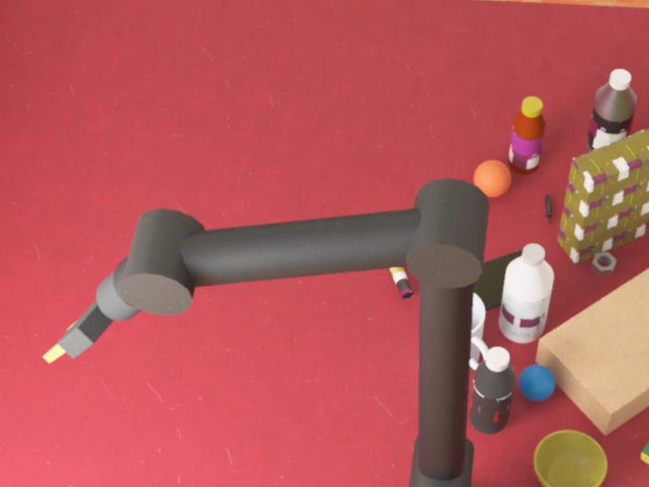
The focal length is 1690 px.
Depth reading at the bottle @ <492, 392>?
227 centimetres
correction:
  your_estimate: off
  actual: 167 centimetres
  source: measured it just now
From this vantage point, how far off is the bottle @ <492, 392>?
167 centimetres
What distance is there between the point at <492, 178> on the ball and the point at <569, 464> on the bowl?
35 centimetres
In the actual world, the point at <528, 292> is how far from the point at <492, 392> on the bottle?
12 centimetres
